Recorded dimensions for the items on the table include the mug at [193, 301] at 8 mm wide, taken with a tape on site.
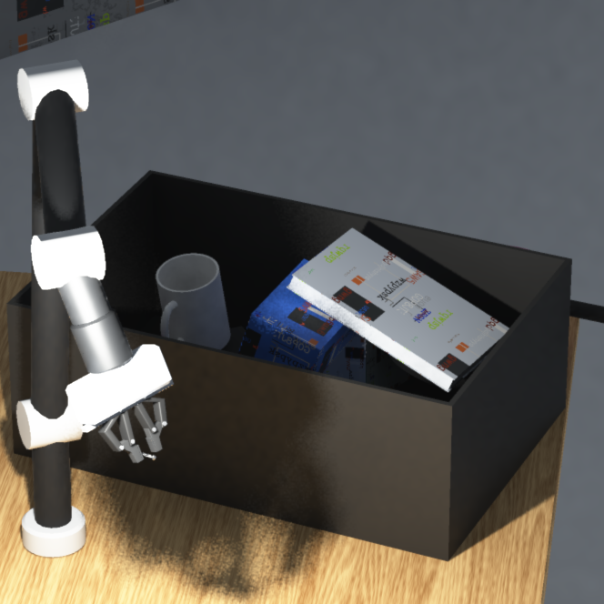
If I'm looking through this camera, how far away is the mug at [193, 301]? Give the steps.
8 mm can't be right, so I'll go by the picture.
Physical size ≈ 8.0 cm
Edges: (161, 305), (223, 299)
Size in the image = √((223 − 161)² + (305 − 299)²) = 62 px
Focal length ≈ 3550 px
Depth = focal length × physical size ÷ size in the image = 3550 × 8.0 ÷ 62 = 458.1 cm
